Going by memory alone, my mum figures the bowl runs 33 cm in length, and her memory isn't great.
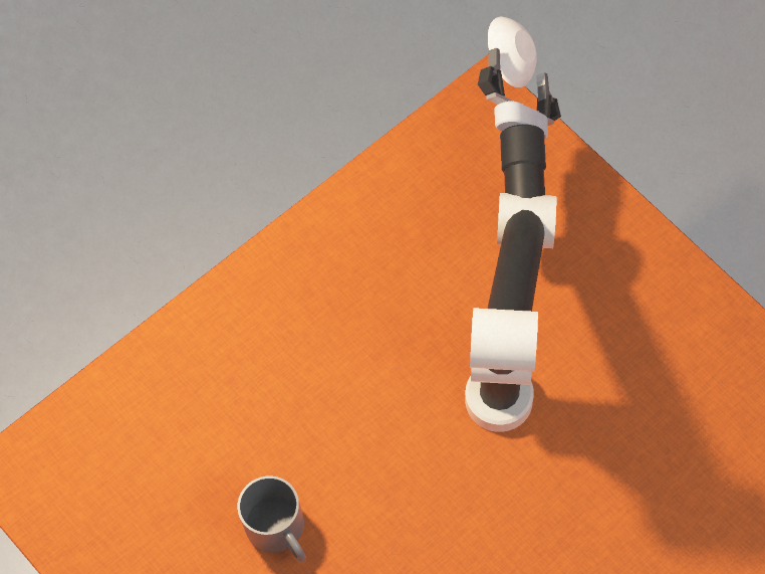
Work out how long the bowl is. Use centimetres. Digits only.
9
